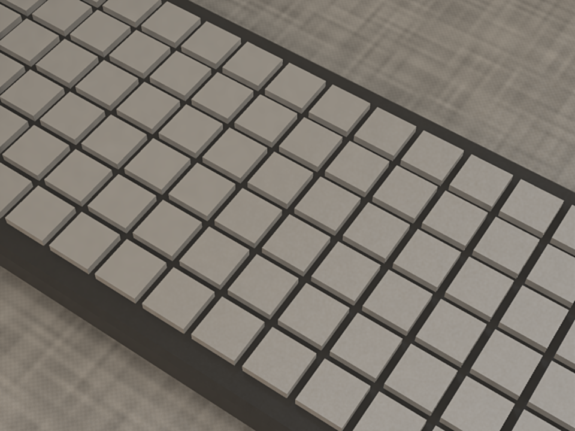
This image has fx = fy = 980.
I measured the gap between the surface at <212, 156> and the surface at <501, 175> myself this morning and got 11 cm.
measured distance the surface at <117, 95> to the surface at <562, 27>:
20 cm
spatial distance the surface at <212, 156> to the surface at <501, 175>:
11 cm
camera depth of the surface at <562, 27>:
45 cm
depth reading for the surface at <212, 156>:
38 cm
